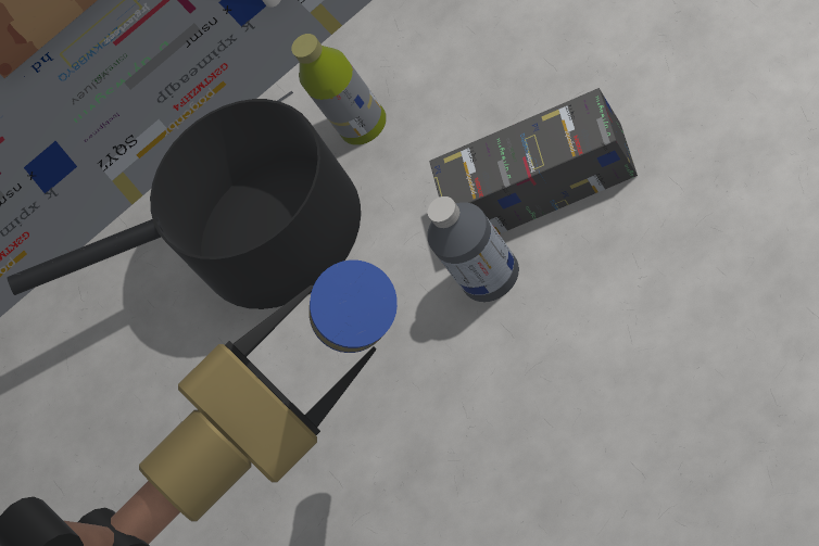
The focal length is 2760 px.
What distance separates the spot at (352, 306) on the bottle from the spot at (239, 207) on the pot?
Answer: about 0.69 m
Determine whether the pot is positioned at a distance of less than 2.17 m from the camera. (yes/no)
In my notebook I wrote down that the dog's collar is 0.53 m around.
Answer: no
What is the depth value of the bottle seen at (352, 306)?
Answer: about 2.4 m
